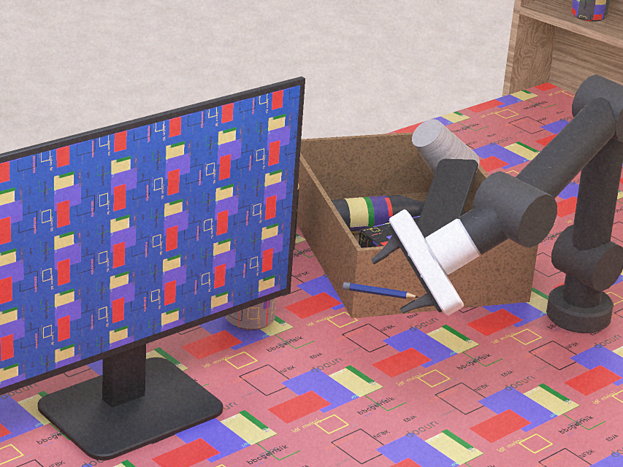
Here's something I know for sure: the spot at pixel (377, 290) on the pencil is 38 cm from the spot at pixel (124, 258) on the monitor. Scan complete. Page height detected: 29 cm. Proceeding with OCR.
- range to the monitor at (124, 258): 239 cm.
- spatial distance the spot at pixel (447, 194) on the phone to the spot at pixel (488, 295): 20 cm.
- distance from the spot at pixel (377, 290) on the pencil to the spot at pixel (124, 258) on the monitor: 38 cm.
